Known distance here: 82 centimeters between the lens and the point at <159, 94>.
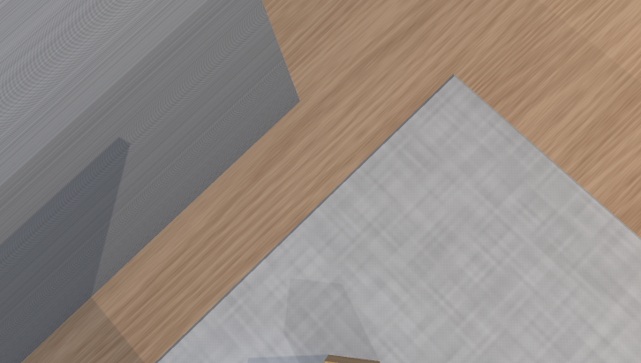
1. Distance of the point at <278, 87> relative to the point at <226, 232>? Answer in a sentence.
It comes to 35.8 centimeters.
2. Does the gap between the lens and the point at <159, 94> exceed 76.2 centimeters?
yes
